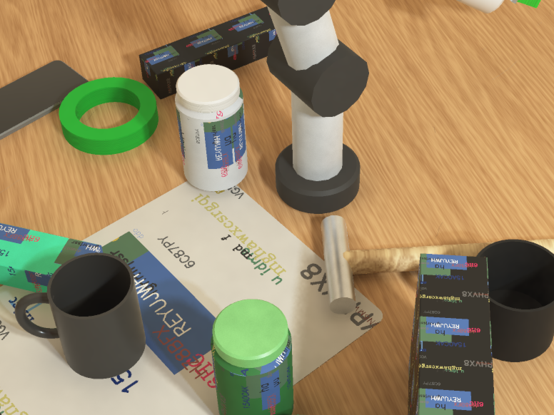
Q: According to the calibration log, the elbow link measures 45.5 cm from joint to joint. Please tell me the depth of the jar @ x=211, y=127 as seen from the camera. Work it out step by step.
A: Real size ≈ 7.0 cm
Opposite edges: (178, 129), (244, 125)
Size in the image = √((244 - 178)² + (129 - 125)²) = 66 px
Focal length ≈ 1010 px
Depth = focal length · real size / size in the image = 1010 · 7.0 / 66 = 107.1 cm
